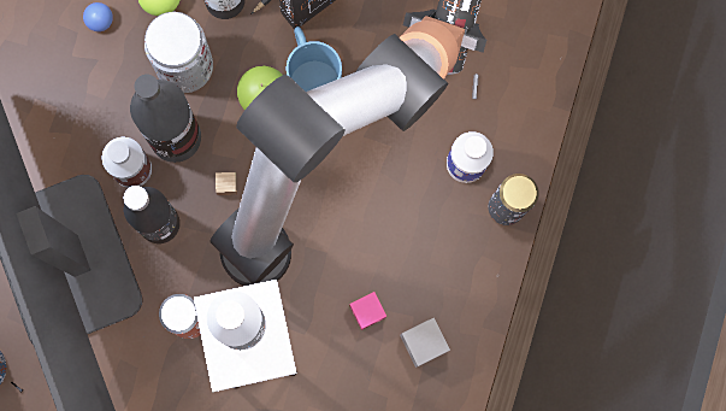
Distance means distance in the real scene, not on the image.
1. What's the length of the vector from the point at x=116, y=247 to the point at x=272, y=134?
about 61 centimetres
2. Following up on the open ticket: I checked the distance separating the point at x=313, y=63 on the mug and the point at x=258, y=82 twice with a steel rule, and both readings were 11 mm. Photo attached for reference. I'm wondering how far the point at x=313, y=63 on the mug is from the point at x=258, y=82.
I think there's been a mix-up: it looks like 11 centimetres, not 11 mm.
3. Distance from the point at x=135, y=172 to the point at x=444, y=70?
about 49 centimetres
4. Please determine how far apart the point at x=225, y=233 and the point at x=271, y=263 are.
about 7 centimetres
